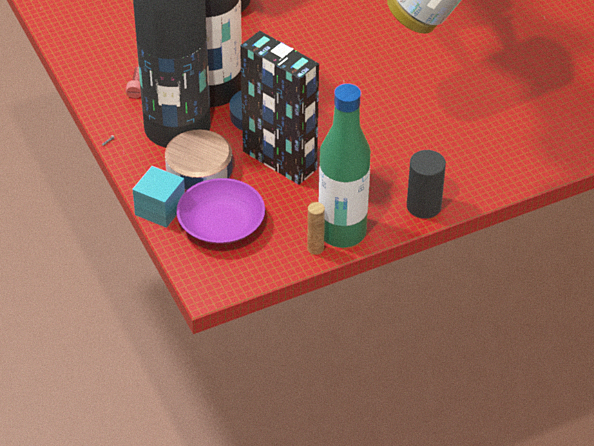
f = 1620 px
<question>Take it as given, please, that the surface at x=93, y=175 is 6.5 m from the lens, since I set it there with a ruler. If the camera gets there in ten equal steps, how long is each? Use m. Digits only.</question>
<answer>0.65</answer>
